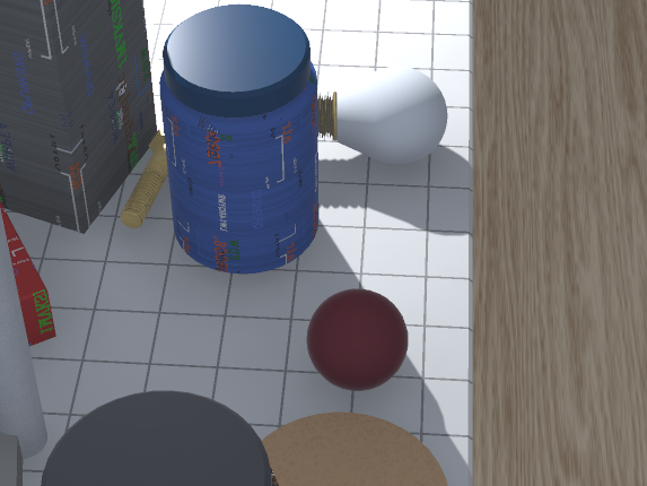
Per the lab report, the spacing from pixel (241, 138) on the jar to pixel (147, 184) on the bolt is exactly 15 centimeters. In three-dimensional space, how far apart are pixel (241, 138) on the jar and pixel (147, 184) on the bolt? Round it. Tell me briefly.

I get 15 centimeters.

